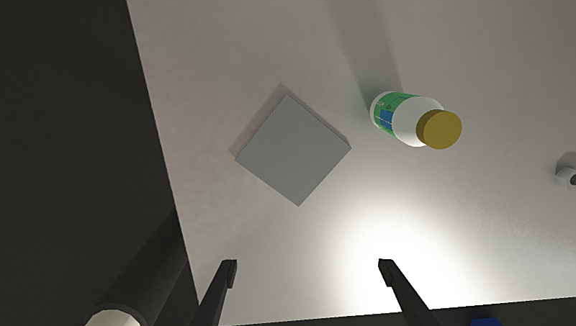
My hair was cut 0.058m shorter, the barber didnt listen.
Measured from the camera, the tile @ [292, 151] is 0.327m away.
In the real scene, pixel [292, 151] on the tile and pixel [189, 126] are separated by 0.125m, point to point.
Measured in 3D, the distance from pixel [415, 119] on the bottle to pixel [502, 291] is 0.367m.
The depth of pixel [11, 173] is 1.33m.
